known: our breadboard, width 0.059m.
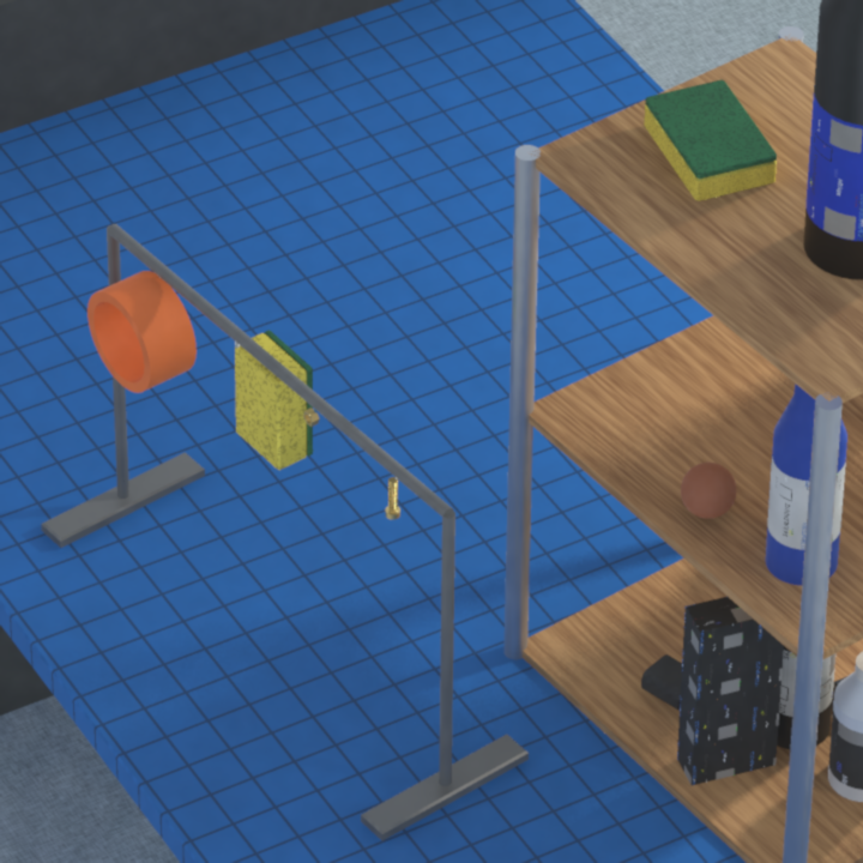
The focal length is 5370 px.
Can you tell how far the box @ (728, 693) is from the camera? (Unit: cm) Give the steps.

True span ≈ 8.7 cm
Edges: (681, 689), (780, 694)
Span in pixels = √((780 − 681)² + (694 − 689)²) = 99 px
Depth = focal length × true span / span in pixels = 5370 × 8.7 / 99 = 471.9 cm
